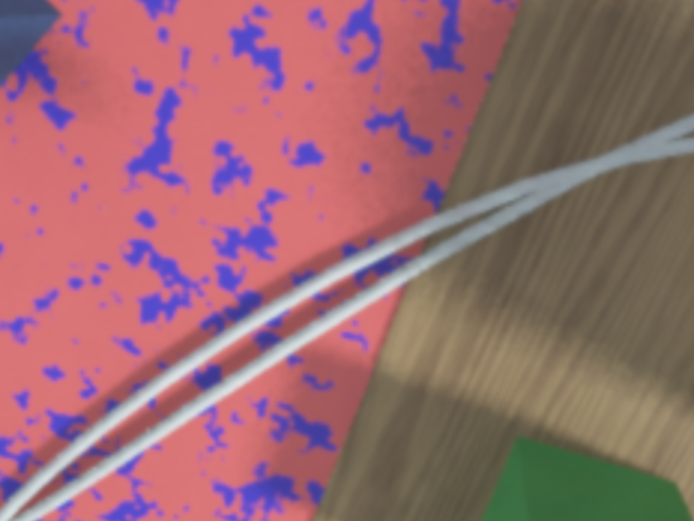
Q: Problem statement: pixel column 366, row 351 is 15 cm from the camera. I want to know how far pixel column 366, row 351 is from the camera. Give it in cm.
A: 15 cm
